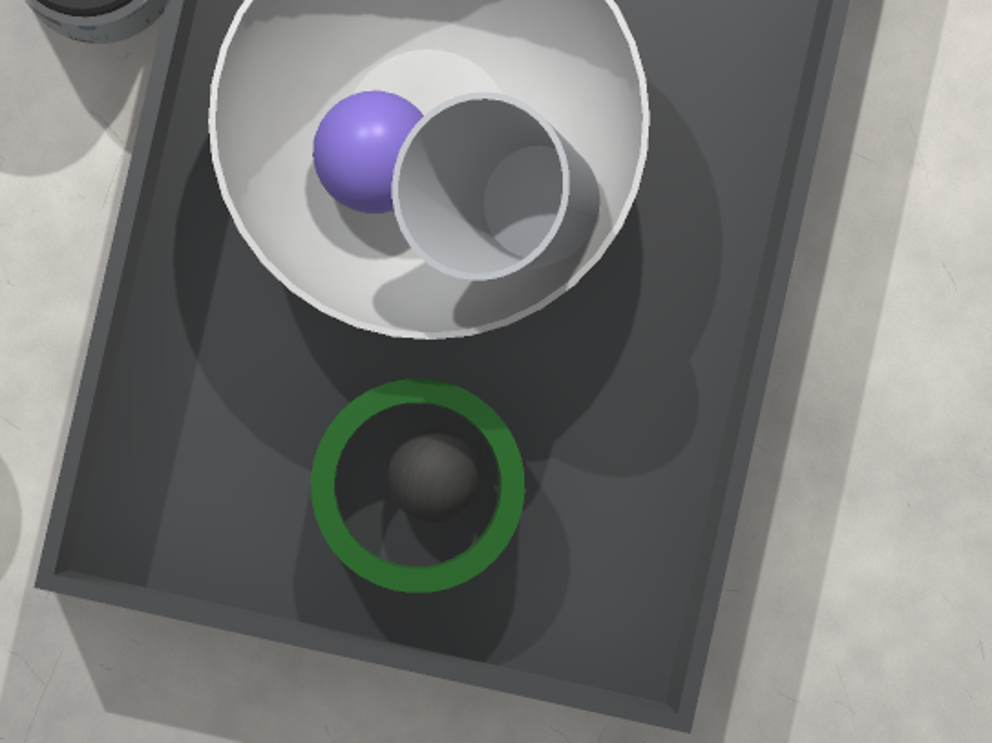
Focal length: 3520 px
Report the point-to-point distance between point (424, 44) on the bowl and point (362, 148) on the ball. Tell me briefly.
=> Approximately 0.3 ft.
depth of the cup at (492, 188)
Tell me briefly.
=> The depth is 5.3 ft.
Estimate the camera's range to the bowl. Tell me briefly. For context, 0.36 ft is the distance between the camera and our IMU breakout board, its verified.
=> Somewhere near 5.4 ft.
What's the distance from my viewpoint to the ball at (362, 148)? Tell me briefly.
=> Its depth is about 5.2 ft.
